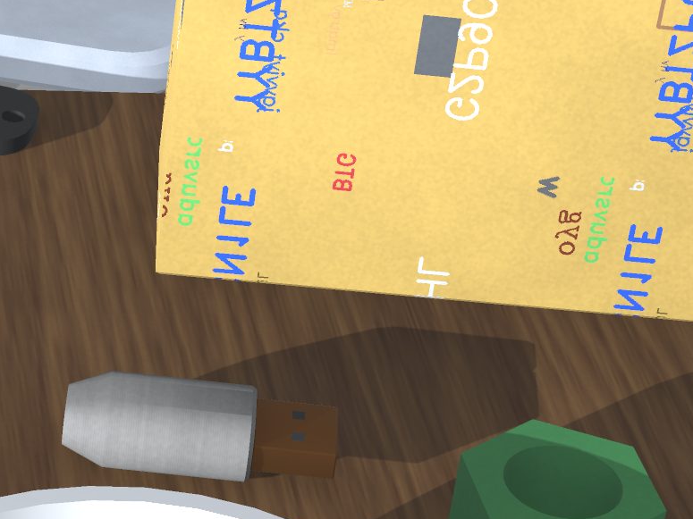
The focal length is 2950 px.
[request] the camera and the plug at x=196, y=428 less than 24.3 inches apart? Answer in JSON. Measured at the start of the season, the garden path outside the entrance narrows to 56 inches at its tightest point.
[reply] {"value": true}
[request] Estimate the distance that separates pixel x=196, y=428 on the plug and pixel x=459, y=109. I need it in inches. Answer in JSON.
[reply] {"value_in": 2.7}
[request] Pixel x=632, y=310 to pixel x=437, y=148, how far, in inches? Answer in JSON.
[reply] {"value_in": 1.7}
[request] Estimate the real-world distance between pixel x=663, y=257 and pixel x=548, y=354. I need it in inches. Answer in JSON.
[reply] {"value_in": 1}
